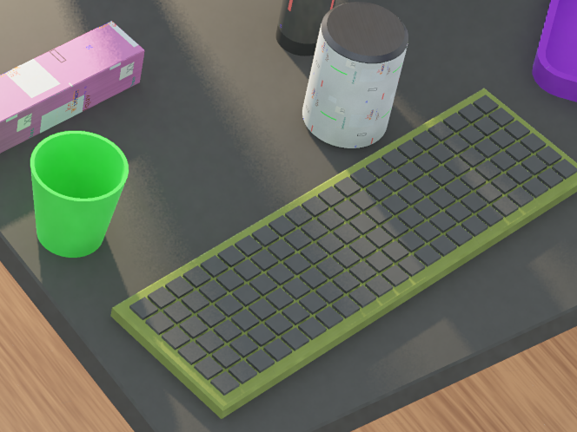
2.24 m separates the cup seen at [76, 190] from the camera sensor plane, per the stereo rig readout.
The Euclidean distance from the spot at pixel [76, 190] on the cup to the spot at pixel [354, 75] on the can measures 0.25 m.
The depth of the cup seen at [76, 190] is 2.24 m.
